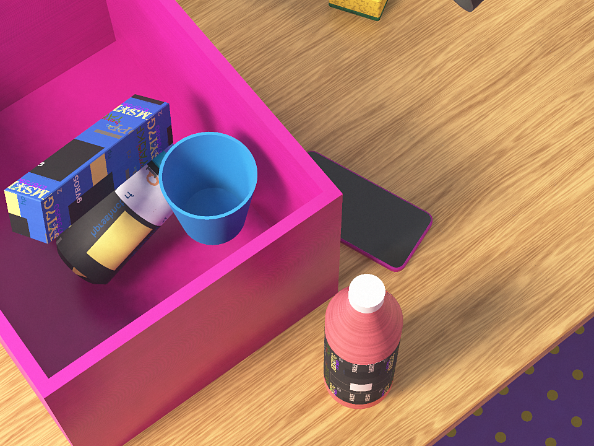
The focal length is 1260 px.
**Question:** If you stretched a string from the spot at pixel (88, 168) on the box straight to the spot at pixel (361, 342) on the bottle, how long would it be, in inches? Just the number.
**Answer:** 10.9

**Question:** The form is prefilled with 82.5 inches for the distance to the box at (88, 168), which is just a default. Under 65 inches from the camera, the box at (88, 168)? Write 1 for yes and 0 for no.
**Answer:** 1

